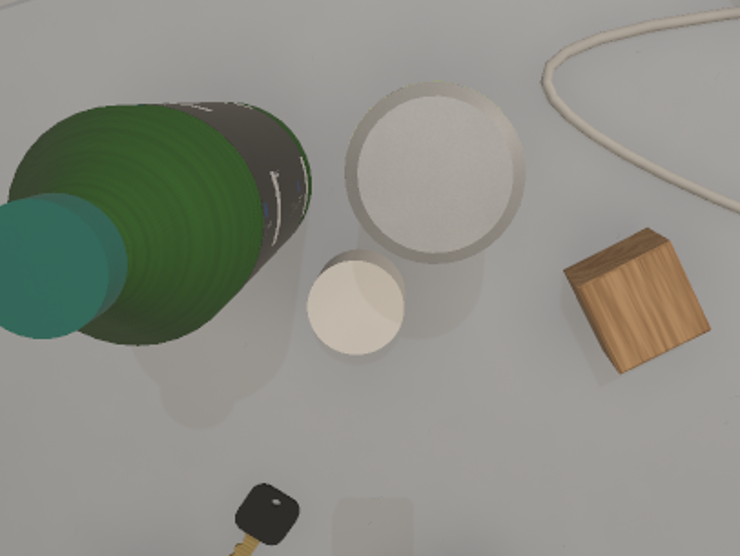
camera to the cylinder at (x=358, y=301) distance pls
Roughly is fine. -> The depth at the cylinder at (x=358, y=301) is 39 cm.
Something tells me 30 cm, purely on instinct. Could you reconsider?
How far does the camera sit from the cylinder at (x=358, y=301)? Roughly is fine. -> The distance from the camera to the cylinder at (x=358, y=301) is 39 cm.
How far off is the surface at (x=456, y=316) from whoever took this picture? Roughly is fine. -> Relative to the camera, the surface at (x=456, y=316) sits at a depth of 42 cm.
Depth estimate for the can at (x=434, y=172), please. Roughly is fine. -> The range from the camera to the can at (x=434, y=172) is 27 cm.
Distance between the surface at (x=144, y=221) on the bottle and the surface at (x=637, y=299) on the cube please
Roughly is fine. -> Taking depth into account, the surface at (x=144, y=221) on the bottle and the surface at (x=637, y=299) on the cube are 21 cm apart.
